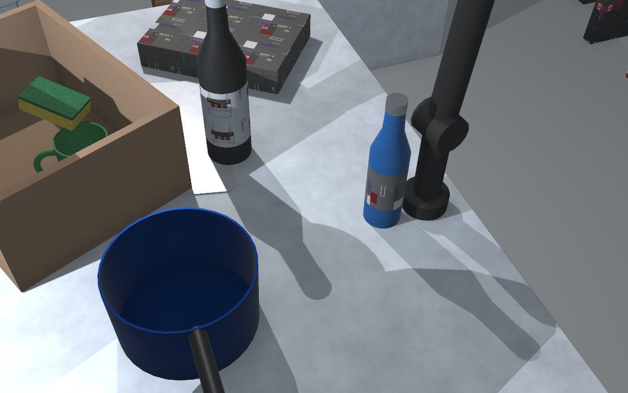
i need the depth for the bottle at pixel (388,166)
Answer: 965 mm
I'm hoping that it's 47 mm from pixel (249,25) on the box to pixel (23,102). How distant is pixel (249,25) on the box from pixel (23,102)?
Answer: 480 mm
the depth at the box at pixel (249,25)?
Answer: 1352 mm
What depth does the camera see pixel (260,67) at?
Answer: 1257 mm
